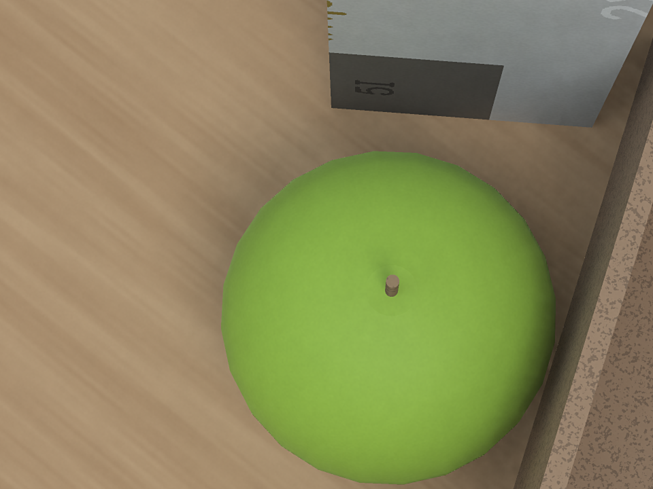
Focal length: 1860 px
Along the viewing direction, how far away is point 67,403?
417 millimeters
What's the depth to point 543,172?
426 millimeters
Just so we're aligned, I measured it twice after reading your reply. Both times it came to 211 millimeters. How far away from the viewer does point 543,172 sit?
211 millimeters
